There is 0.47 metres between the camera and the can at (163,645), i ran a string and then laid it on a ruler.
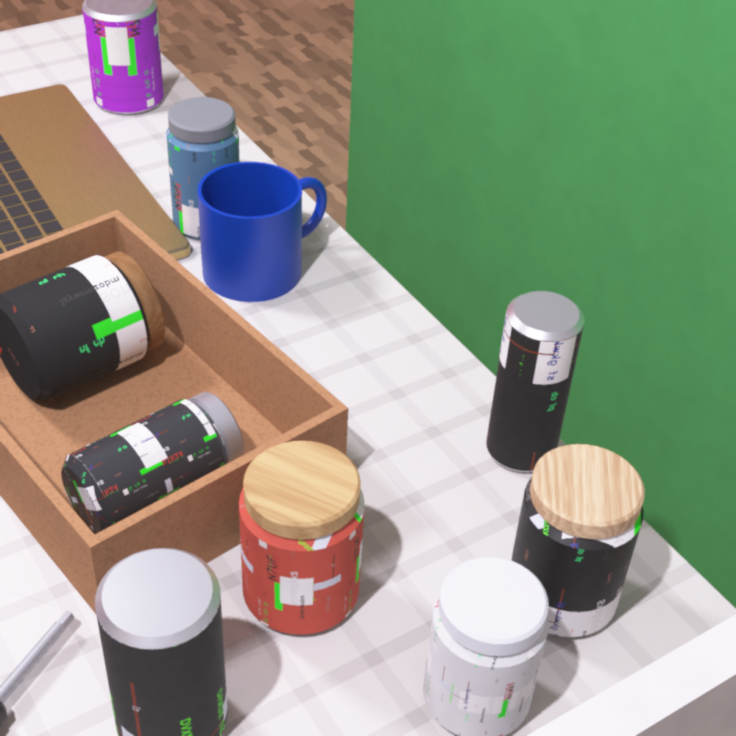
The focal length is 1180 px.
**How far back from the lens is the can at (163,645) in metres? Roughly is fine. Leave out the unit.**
0.47

